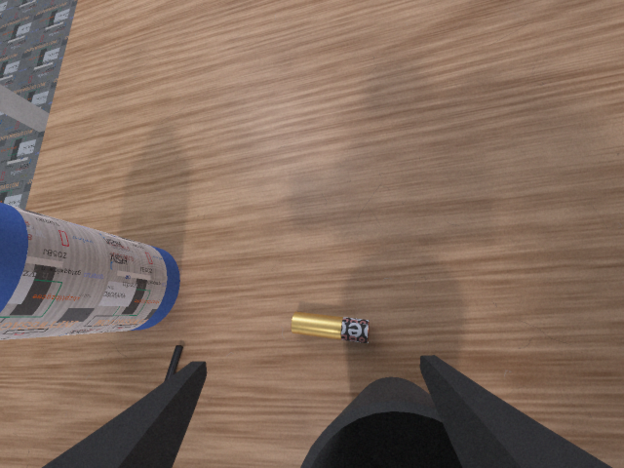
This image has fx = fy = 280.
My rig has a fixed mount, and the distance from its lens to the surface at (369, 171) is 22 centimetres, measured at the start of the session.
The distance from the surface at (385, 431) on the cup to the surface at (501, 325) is 9.6 centimetres.
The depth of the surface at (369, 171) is 22 centimetres.
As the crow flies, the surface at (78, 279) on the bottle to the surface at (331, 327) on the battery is 14.8 centimetres.
